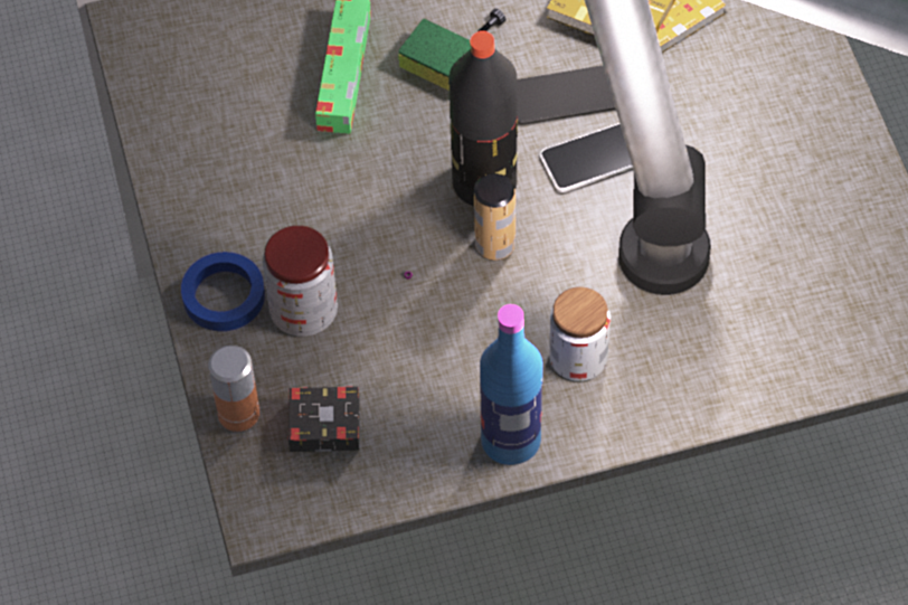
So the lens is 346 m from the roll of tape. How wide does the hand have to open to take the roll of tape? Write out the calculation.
346 m can't be right, so I'll go by the picture.
Distance from the camera ≈ 345.8 cm
Edge pixels: (182, 299), (263, 283)
Span in pixels = √((263 - 182)² + (299 - 283)²) = 83 px
Focal length ≈ 2660 px
Actual span = distance from the camera × span in pixels / focal length = 345.8 × 83 / 2660 = 10.8 cm
